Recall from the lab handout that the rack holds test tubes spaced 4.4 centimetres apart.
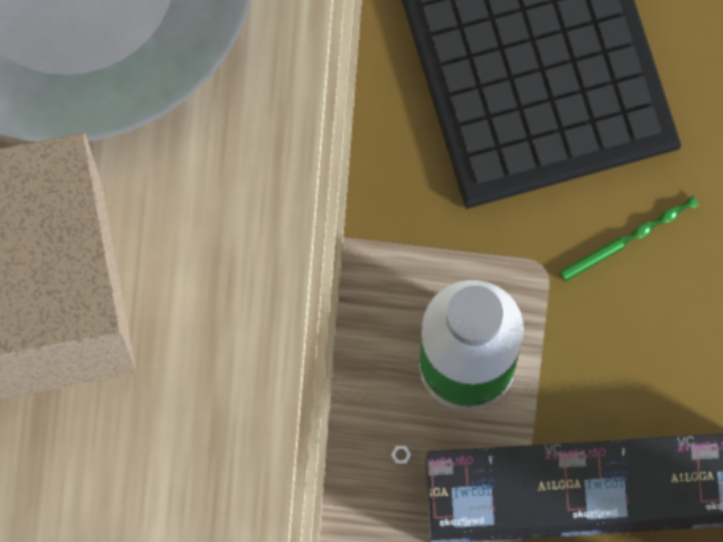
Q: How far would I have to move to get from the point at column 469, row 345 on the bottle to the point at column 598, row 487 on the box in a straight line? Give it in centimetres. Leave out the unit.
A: 12.1
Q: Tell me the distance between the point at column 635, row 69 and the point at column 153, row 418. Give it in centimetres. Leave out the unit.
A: 57.6
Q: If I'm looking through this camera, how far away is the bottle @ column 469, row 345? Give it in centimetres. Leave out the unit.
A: 156.6
